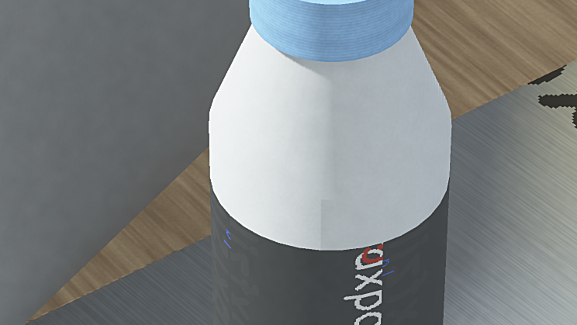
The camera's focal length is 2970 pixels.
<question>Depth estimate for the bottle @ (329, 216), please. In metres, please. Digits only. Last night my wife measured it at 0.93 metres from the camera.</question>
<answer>0.93</answer>
